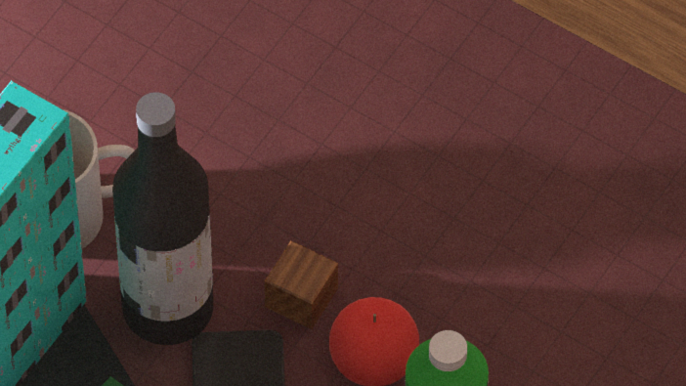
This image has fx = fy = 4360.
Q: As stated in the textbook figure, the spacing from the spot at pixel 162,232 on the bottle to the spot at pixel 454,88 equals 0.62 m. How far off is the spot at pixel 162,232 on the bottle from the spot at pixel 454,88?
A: 0.62 m
